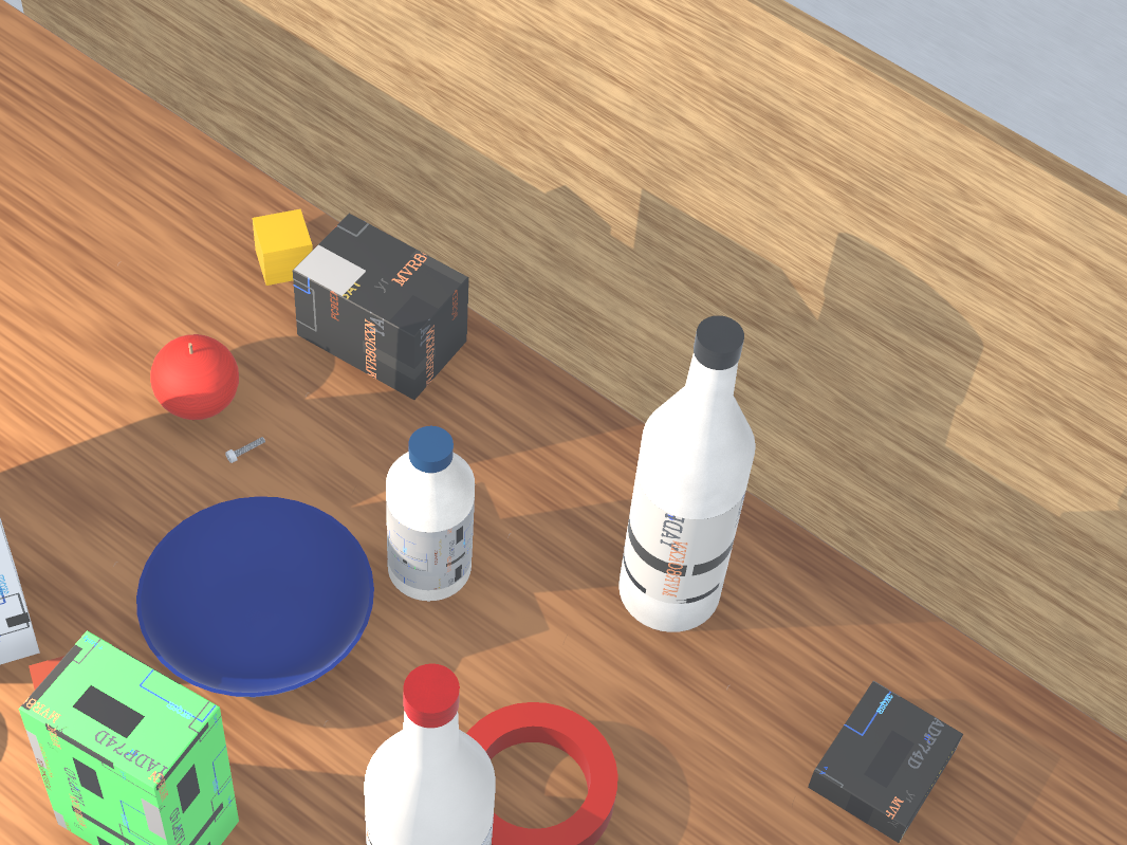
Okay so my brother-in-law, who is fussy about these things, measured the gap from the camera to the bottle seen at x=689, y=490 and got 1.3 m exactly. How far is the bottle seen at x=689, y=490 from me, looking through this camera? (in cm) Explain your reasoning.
Depth = 130.0 cm (from the question)
Answer: 130.0 cm
